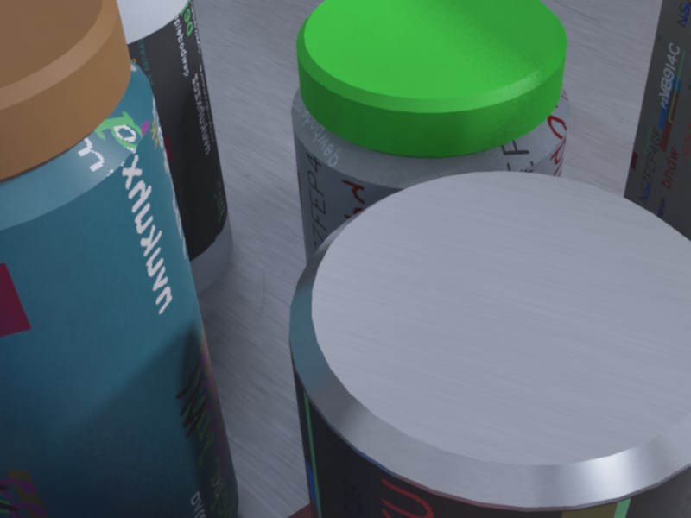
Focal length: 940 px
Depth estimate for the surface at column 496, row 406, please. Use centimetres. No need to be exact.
14 cm or so.
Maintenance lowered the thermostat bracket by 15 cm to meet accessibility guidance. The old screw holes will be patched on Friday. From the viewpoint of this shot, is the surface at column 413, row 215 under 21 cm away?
Yes.
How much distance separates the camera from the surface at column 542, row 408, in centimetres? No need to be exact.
Depth: 14 cm.
